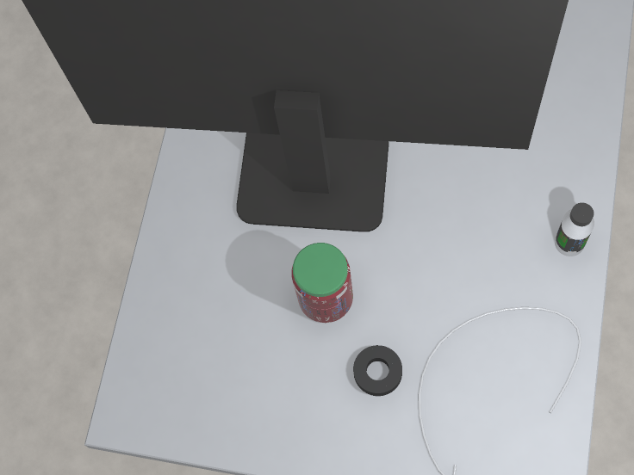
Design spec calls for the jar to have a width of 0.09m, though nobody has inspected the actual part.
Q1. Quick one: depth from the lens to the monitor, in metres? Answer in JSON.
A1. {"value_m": 1.33}

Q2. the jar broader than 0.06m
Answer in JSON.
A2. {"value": true}

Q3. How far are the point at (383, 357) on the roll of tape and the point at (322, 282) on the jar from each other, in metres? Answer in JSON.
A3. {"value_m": 0.16}

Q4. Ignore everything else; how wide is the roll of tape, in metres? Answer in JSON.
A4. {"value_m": 0.07}

